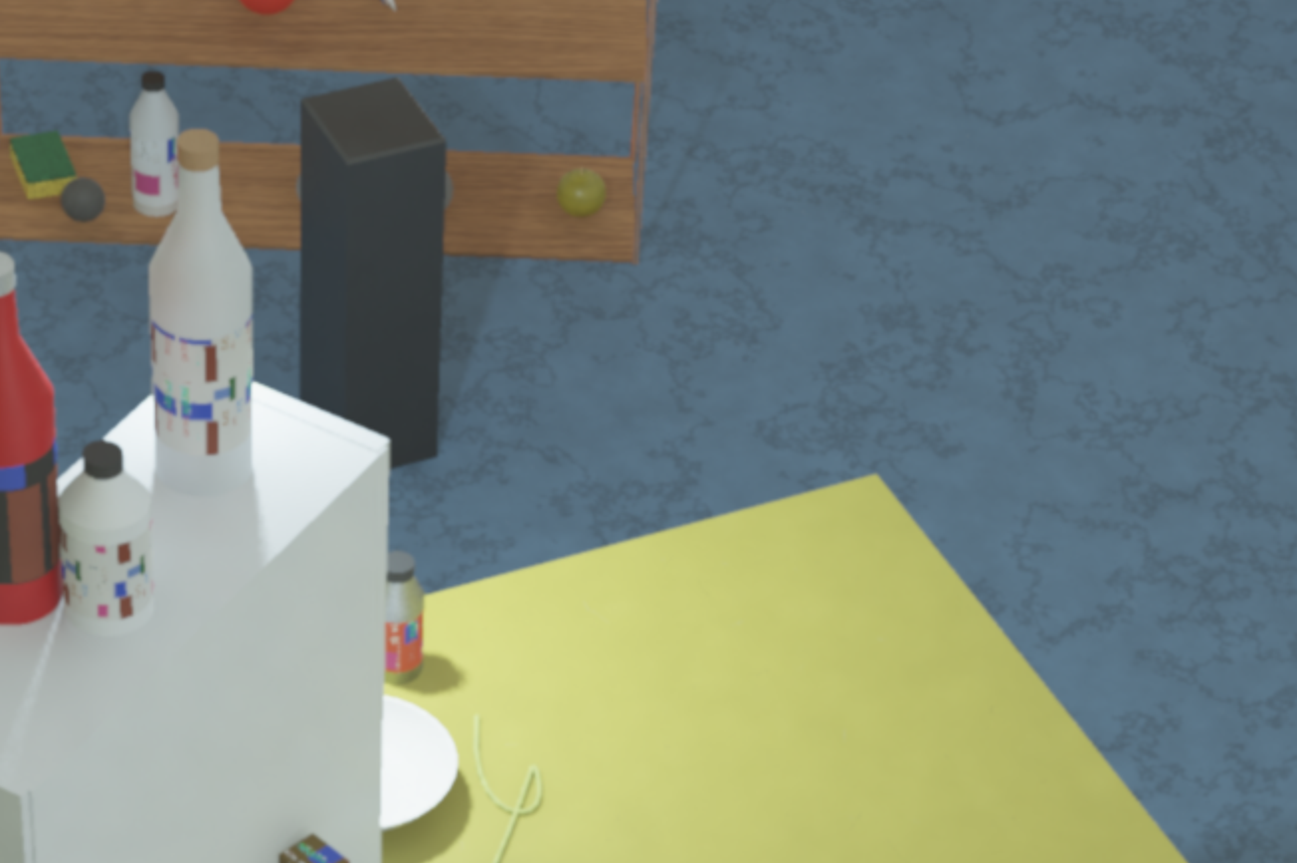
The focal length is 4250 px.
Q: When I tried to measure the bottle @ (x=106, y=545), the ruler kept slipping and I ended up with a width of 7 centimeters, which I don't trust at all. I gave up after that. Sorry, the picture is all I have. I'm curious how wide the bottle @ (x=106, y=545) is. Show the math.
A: Depth: about 309.5 cm
Edges: (60, 540), (151, 535)
Size in the image = sqrt((151 - 60)^2 + (540 - 535)^2) = 91 px
Physical size = depth * size in the image / focal length = 309.5 * 91 / 4250 = 6.6 cm
